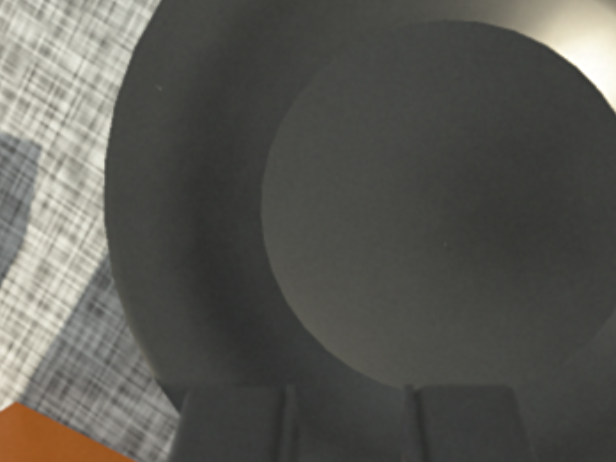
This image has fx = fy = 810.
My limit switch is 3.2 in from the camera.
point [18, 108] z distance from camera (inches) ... 9
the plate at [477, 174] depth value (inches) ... 8
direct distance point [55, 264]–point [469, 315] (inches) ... 5
